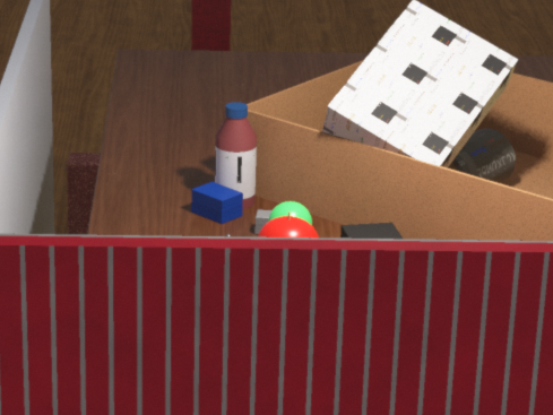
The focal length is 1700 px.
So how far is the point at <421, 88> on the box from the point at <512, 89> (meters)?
0.33
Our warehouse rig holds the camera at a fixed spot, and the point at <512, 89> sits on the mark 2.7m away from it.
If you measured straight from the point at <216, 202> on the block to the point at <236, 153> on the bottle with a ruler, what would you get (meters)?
0.08
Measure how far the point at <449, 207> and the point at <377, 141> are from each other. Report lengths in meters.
0.14
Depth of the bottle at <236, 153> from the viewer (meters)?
2.44
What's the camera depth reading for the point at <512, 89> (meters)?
2.7
